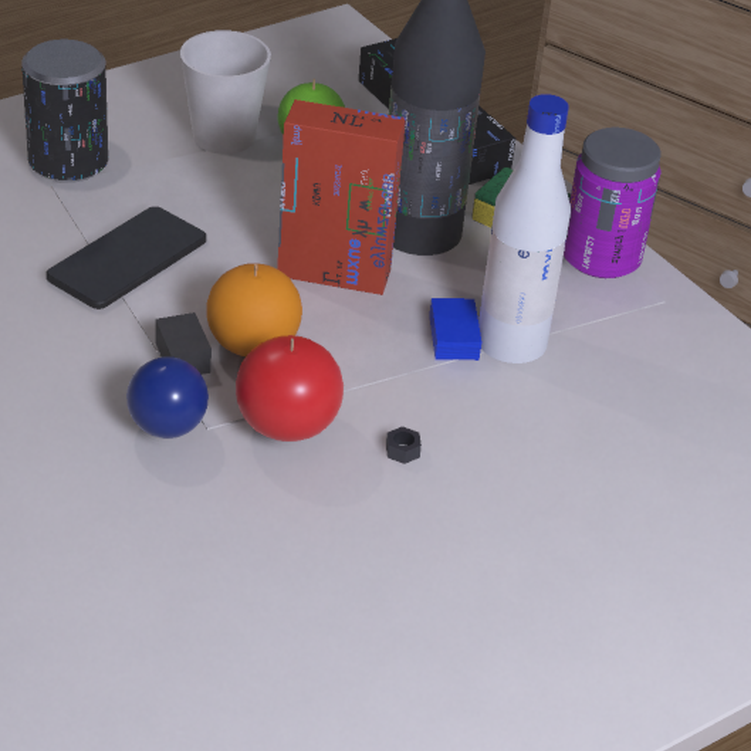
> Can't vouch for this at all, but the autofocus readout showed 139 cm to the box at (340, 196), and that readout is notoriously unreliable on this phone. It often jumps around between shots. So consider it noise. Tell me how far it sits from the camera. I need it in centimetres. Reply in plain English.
The depth of the box at (340, 196) is 154 cm.
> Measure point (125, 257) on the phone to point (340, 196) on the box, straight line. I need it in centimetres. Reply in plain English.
Measured point to point, point (125, 257) on the phone and point (340, 196) on the box are 20 cm apart.
